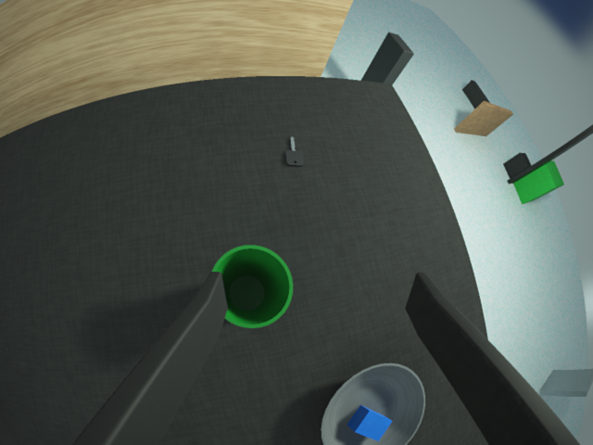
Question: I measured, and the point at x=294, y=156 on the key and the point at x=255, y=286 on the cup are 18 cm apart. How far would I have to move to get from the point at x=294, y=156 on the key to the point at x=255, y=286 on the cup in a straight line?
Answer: The stated value is 18 cm.

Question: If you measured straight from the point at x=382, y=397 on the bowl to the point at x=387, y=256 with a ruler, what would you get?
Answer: 19 cm

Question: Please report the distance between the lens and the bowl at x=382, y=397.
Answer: 26 cm.

